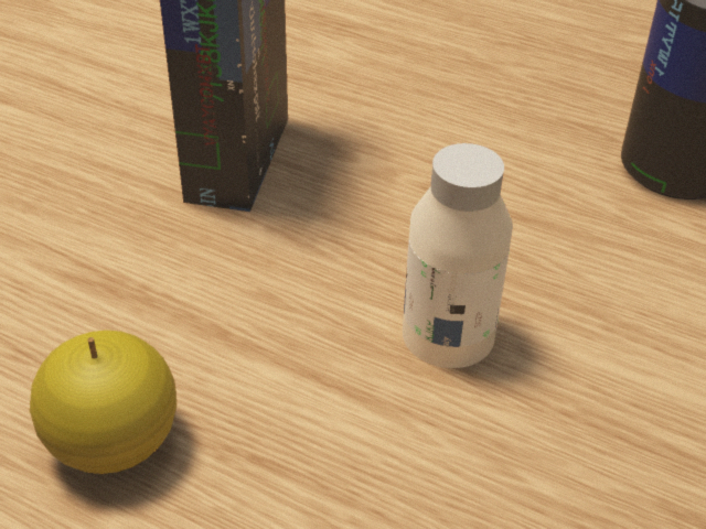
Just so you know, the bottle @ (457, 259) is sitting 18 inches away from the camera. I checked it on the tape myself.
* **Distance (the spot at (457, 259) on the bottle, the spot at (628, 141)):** 7.9 inches
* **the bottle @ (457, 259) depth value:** 18 inches
